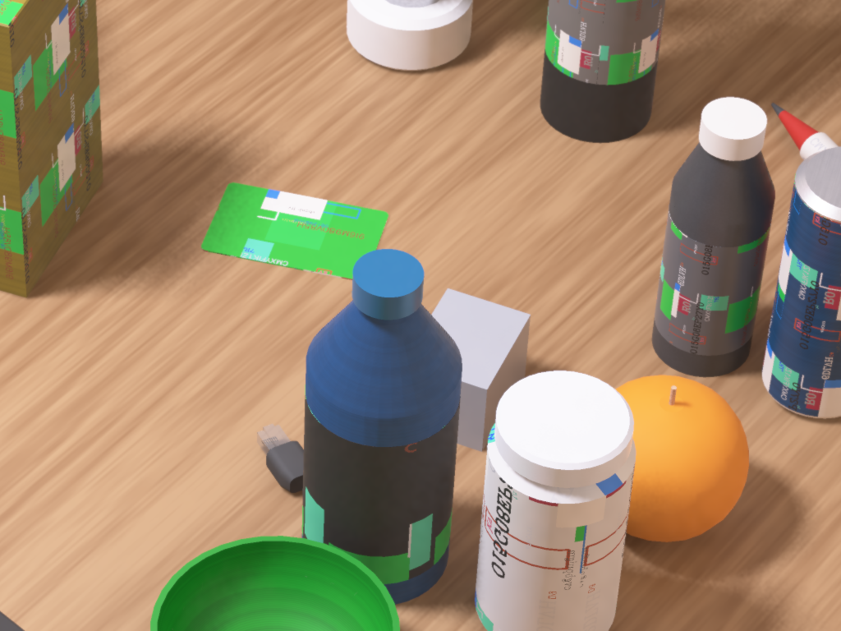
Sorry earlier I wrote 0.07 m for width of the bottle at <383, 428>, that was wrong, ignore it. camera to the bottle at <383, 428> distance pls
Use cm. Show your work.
Actual size ≈ 6.7 cm
Endpoints: (304, 421), (458, 430)
Apparent size = √((458 − 304)² + (430 − 421)²) = 154 px
Focal length ≈ 3030 px
Distance from the camera = focal length × actual size / apparent size = 3030 × 6.7 / 154 = 131.8 cm
